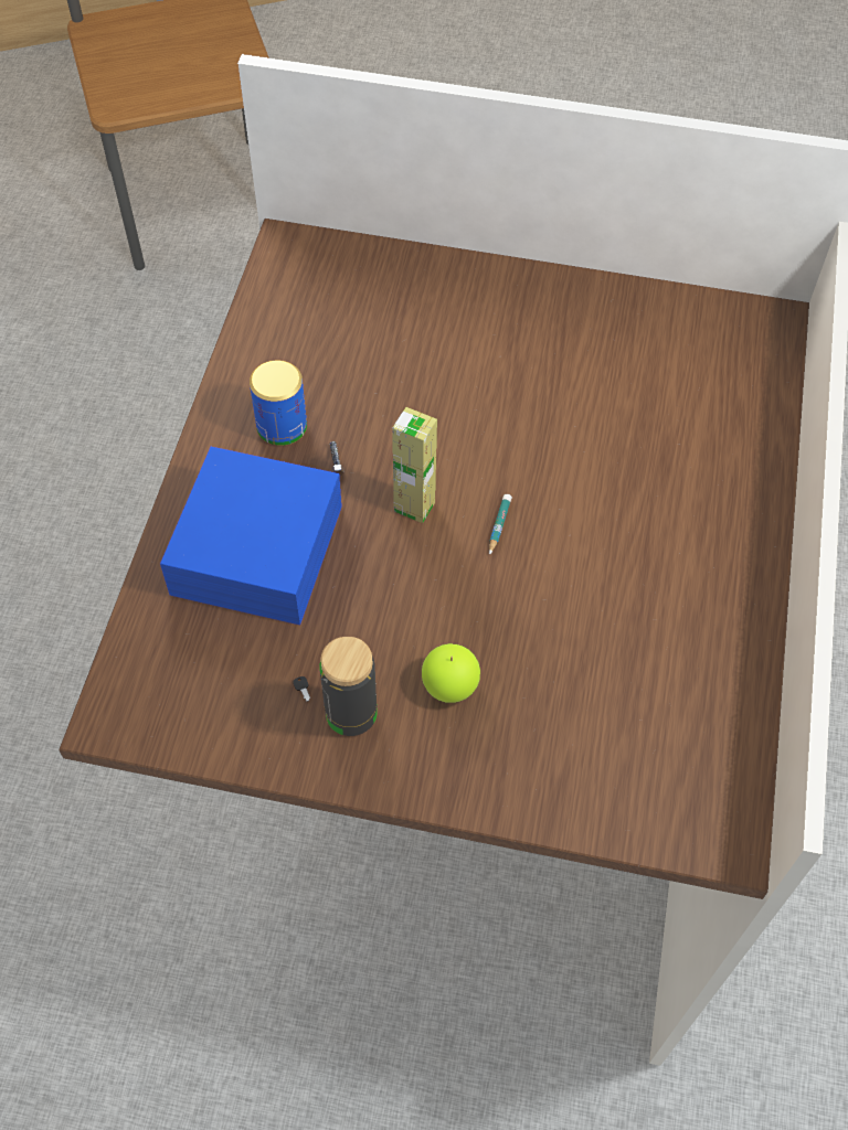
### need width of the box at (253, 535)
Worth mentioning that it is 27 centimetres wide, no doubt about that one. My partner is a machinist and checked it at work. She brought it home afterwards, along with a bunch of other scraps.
27 centimetres.

